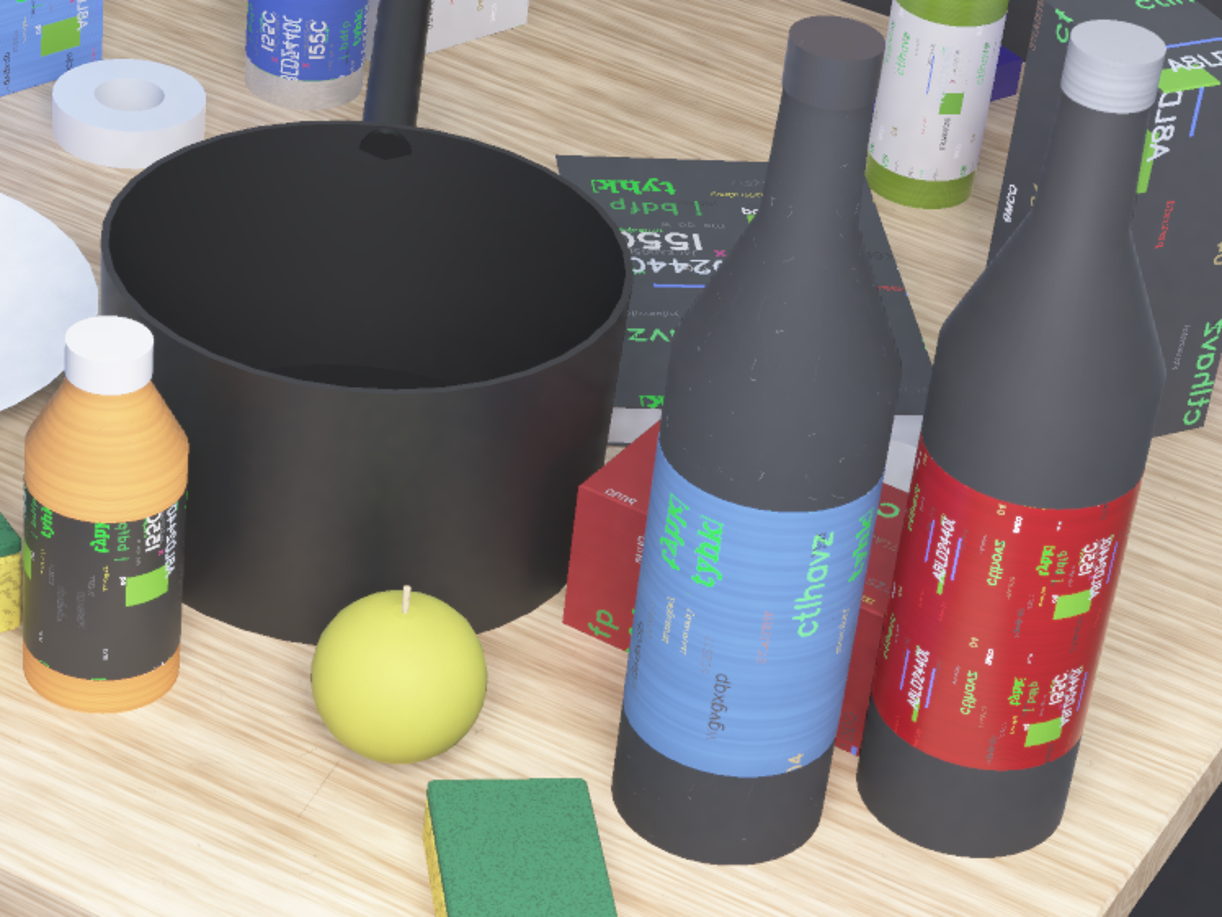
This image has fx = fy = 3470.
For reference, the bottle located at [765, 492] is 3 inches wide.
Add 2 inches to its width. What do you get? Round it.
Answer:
5 inches
